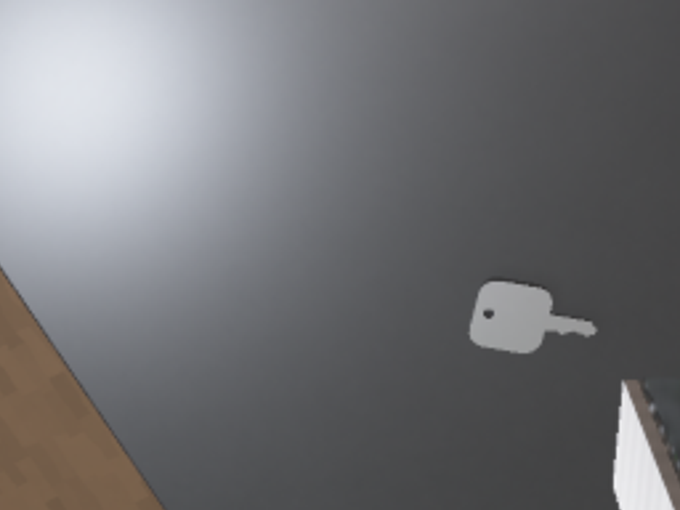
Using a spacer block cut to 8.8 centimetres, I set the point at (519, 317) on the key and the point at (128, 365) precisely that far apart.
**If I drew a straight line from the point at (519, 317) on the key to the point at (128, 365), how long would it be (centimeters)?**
8.8cm

